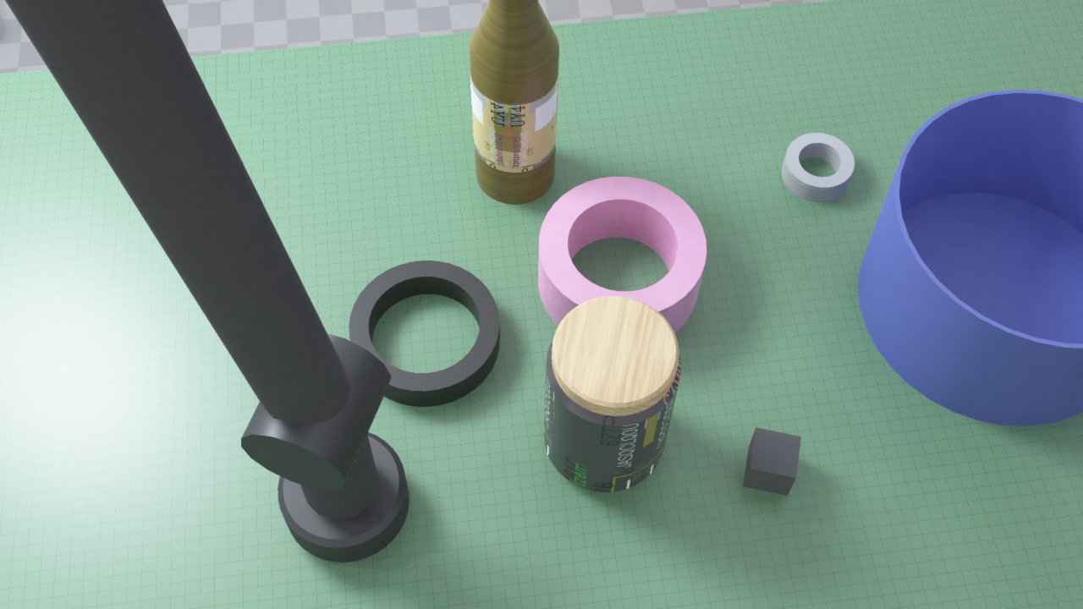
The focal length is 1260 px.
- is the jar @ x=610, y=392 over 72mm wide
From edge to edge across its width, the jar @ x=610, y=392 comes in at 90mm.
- yep
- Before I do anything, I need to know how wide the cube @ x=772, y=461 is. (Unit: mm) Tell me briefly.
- 38mm wide.
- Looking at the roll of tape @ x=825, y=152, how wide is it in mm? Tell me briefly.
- 58mm wide.
